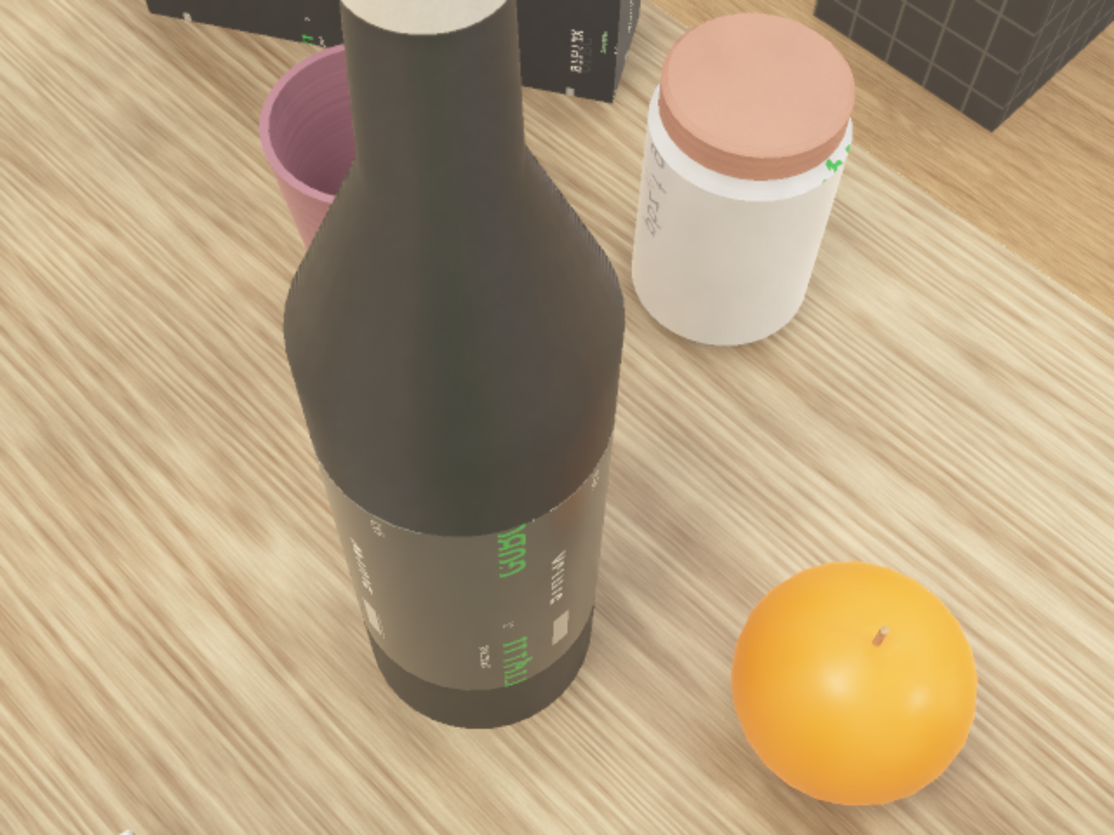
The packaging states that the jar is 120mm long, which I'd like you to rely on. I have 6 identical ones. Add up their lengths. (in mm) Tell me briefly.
It works out to 720mm.
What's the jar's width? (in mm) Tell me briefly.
66mm wide.
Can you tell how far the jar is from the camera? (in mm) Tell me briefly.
It's 428mm away.
